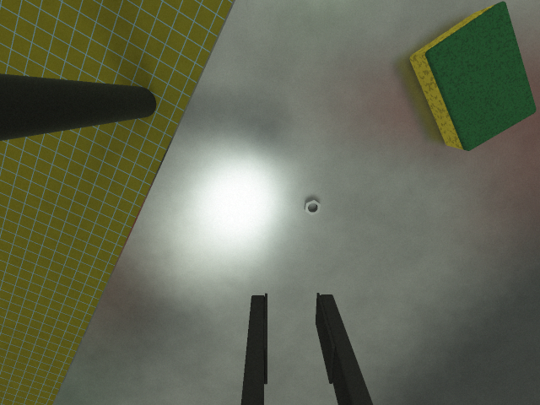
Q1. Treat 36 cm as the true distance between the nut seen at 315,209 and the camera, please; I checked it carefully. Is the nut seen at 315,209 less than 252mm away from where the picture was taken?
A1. No

